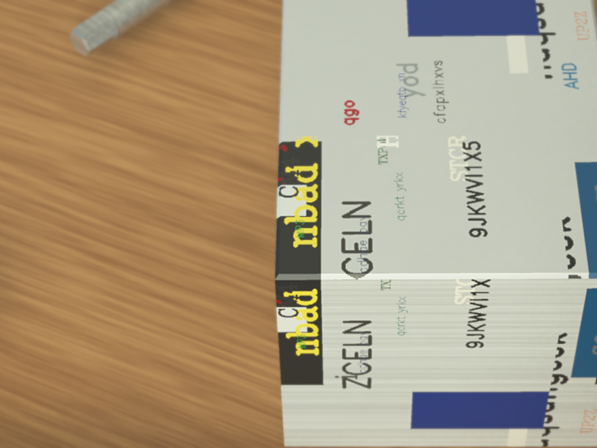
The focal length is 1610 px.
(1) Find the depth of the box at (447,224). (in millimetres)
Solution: 315 millimetres.
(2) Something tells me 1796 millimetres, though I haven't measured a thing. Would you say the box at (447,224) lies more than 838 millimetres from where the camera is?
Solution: No.
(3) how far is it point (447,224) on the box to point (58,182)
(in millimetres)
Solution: 129 millimetres.
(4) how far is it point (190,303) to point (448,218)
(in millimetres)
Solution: 87 millimetres.
